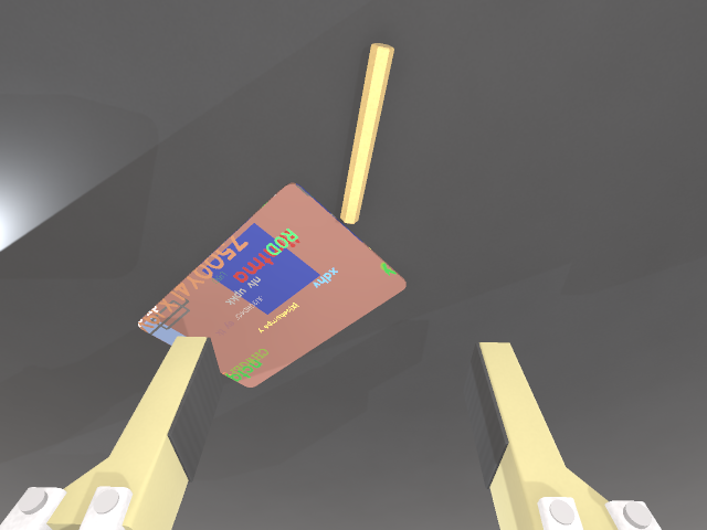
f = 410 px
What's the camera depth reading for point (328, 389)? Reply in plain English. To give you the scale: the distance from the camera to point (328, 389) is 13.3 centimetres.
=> The stated value is 13.3 centimetres.
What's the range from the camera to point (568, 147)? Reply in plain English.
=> 8.3 centimetres.
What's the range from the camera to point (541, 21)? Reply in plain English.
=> Depth: 7 centimetres.
